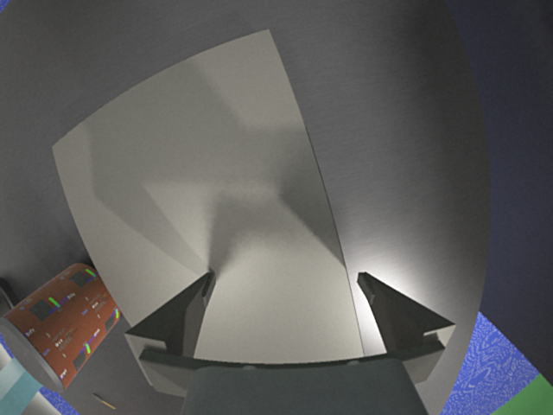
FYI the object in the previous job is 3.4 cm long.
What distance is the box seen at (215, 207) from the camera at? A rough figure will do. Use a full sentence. The camera is separated from the box seen at (215, 207) by 13 cm.
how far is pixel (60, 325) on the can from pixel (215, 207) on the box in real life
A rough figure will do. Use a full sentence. Measured point to point, pixel (215, 207) on the box and pixel (60, 325) on the can are 15 cm apart.
